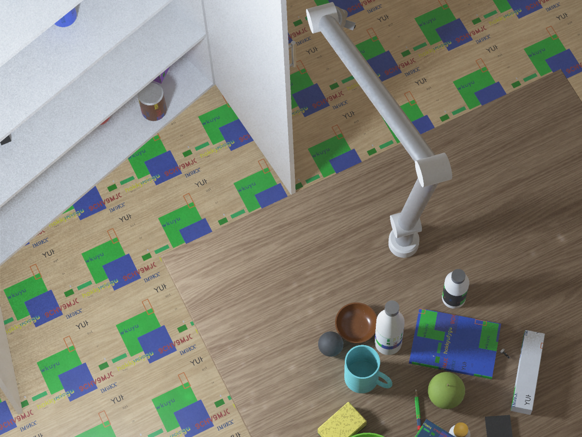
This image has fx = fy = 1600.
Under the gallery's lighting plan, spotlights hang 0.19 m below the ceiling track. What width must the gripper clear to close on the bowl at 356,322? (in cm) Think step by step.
Depth ≈ 354.1 cm
Endpoints: (335, 322), (376, 322)
Size in pixels = 376 - 335 = 41 px
Real size = depth · size in pixels / focal length = 354.1 · 41 / 1600 = 9.1 cm
